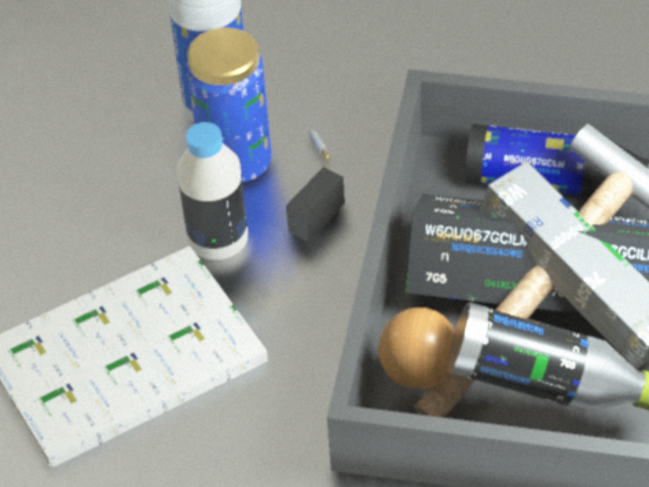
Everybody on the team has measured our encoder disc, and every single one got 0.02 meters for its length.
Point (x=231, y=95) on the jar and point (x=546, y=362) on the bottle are 0.39 meters apart.
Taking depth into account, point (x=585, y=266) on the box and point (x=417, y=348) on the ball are 0.16 meters apart.
